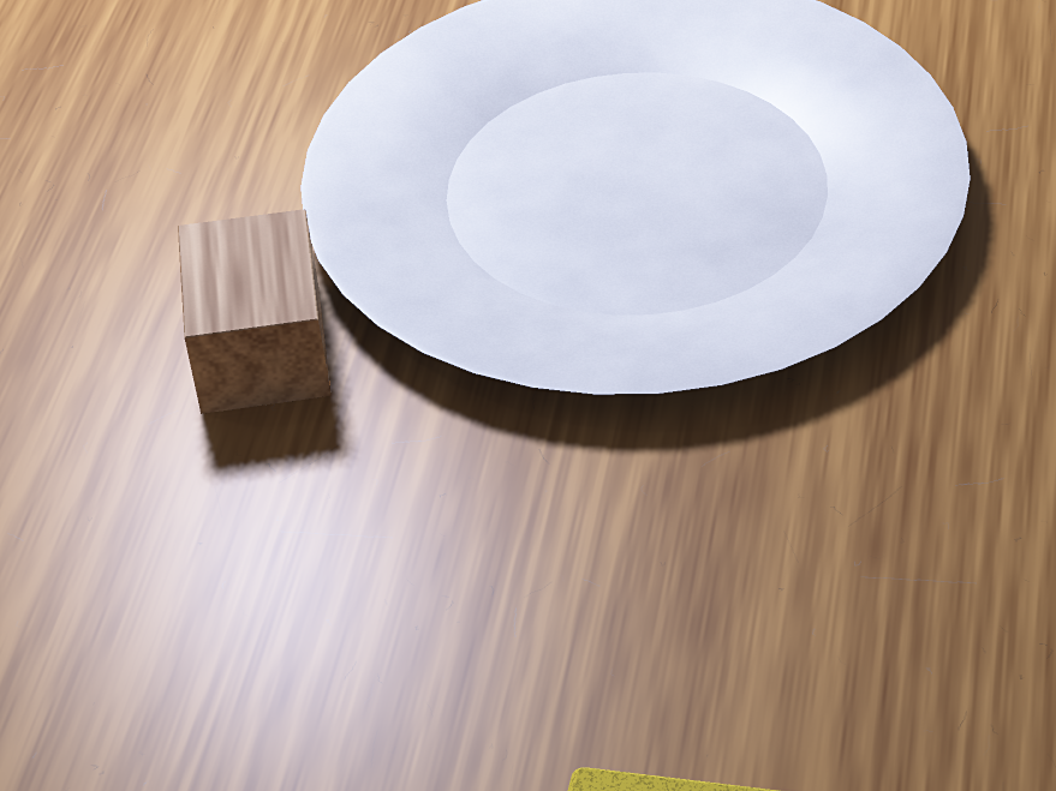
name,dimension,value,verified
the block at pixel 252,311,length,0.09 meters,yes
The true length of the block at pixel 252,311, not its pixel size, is 0.09 meters.
